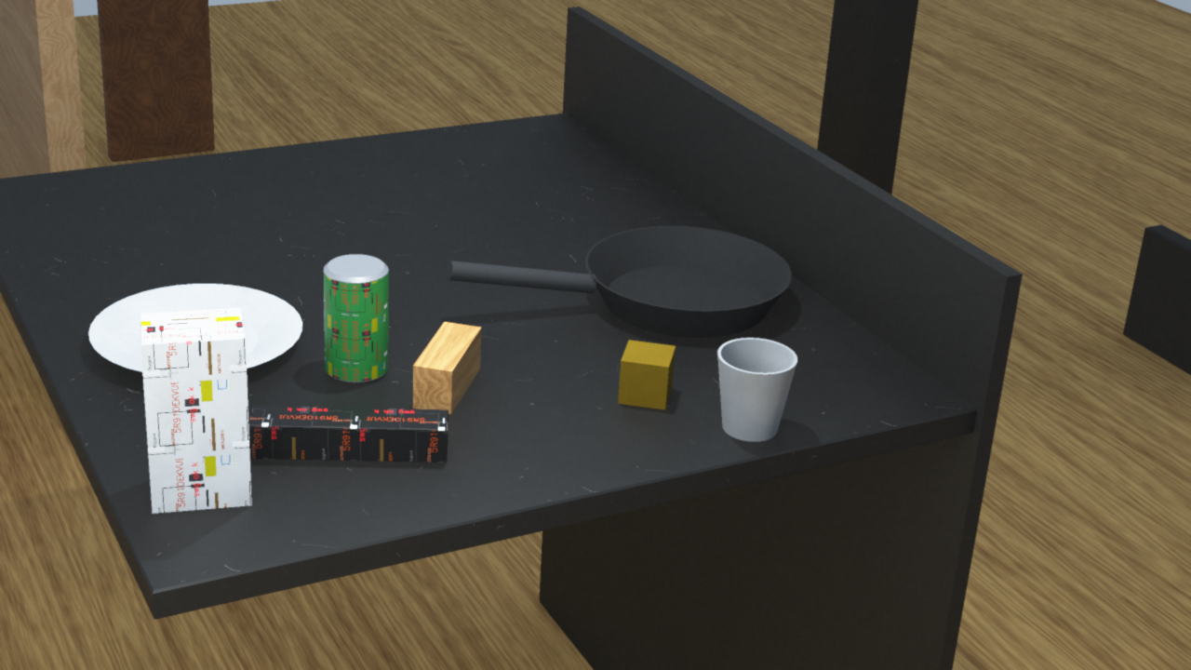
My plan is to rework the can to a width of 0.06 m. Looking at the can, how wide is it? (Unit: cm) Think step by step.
Distance: about 180.7 cm
Edges: (325, 319), (387, 319)
Apparent size = 387 - 325 = 62 px
Focal length: about 1760 px
Actual size = distance * apparent size / focal length = 180.7 * 62 / 1760 = 6.4 cm
